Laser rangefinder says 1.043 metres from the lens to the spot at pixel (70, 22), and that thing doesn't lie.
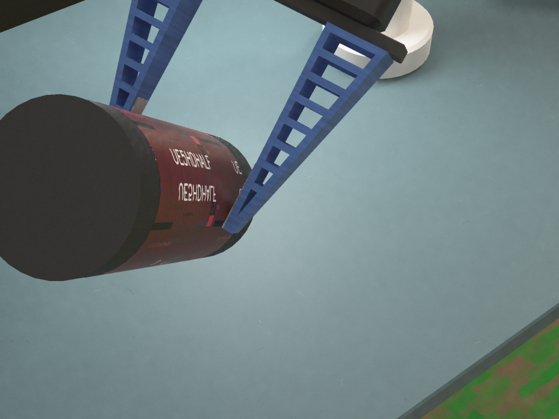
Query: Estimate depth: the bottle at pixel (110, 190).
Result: About 0.289 metres.
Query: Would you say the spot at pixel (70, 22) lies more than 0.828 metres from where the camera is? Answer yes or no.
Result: Yes.
